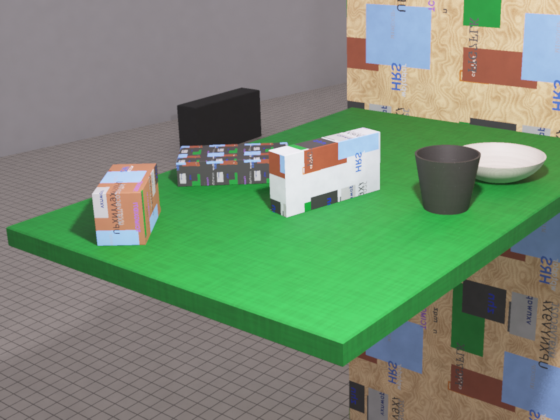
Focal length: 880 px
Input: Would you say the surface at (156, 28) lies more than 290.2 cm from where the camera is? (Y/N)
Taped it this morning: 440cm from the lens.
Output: Y
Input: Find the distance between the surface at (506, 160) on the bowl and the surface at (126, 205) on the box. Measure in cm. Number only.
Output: 58
